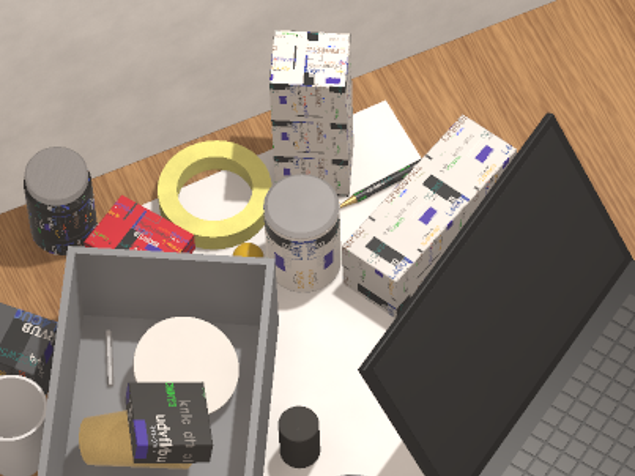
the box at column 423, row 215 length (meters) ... 0.2
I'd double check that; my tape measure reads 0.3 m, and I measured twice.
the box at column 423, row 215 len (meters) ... 0.3
